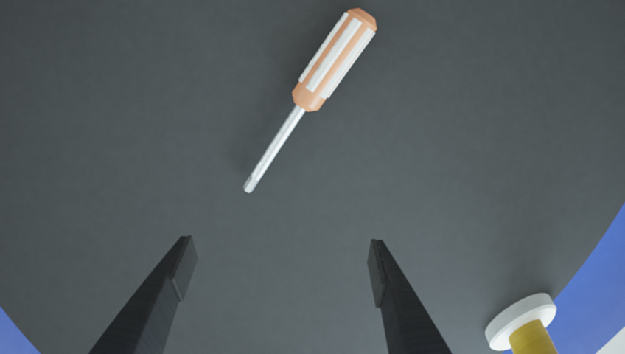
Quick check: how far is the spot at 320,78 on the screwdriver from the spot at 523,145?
13.8 cm.
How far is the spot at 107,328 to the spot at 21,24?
17.8 cm.
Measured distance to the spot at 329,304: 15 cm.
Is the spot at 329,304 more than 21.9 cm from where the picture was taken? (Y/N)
N.
